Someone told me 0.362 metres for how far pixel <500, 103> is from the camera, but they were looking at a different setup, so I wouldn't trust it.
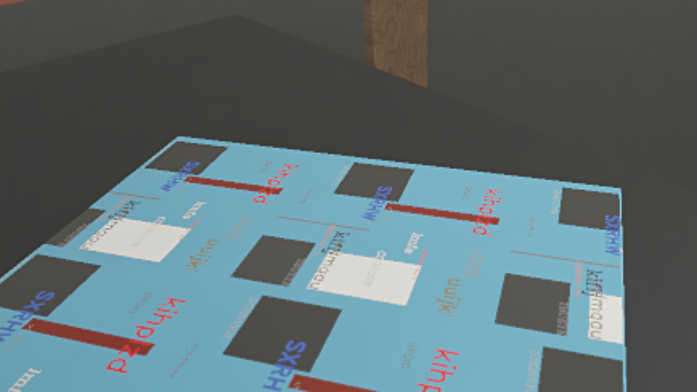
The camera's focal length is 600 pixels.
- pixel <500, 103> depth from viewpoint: 2.286 metres
